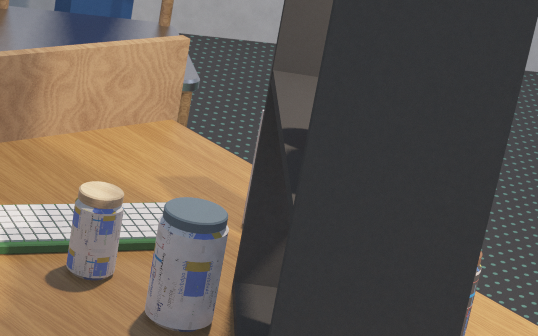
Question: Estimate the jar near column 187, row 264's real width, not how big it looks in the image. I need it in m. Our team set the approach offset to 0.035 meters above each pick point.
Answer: The physical width of the jar near column 187, row 264 comes out to 0.09 meters.

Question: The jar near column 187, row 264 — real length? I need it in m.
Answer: The span of the jar near column 187, row 264 along its longest direction is 0.17 meters.

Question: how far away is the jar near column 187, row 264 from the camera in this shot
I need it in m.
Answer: The range from the camera to the jar near column 187, row 264 is 1.91 meters.

